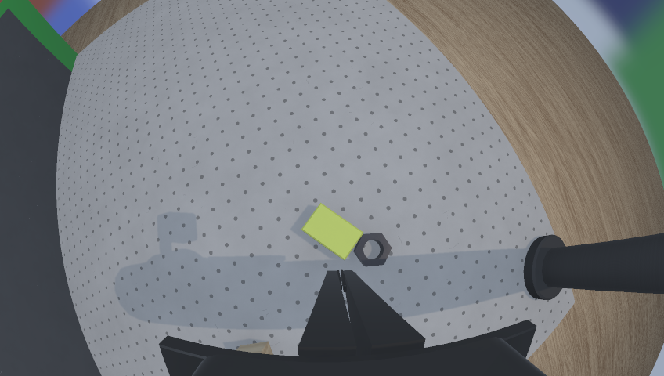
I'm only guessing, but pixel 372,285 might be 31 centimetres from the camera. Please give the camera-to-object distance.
roughly 23.9 centimetres
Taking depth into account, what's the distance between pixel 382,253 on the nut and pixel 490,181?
roughly 17.4 centimetres
